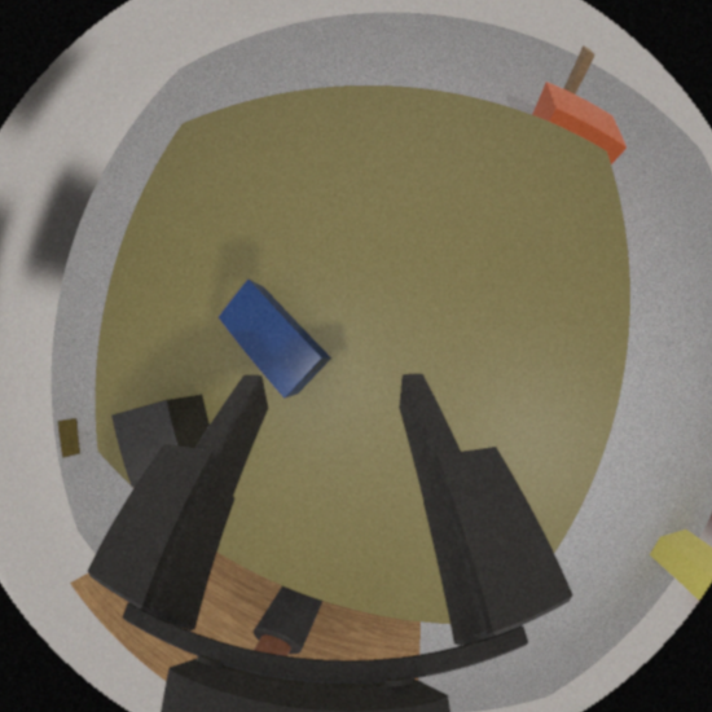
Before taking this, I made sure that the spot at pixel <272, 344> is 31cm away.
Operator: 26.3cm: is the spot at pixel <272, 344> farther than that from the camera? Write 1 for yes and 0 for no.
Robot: 1
